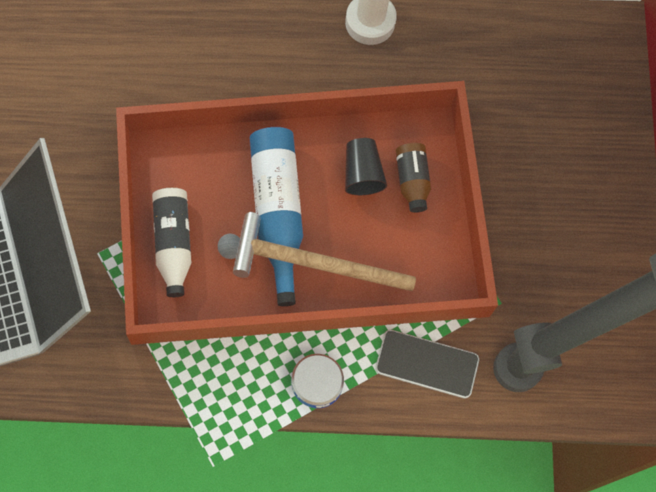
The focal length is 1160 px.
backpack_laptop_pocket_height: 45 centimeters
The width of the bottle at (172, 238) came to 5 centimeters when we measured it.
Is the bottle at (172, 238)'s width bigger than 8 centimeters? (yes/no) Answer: no
